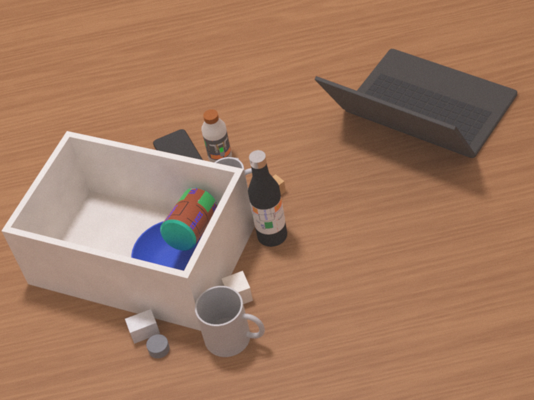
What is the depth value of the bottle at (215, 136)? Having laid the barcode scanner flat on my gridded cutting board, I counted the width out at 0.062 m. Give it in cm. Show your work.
Physical span ≈ 5.0 cm
Edges: (203, 138), (227, 132)
Span in the image = sqrt((227 - 203)^2 + (138 - 132)^2) = 25 px
Focal length ≈ 1090 px
Distance = focal length * physical span / span in the image = 1090 * 5.0 / 25 = 218.0 cm
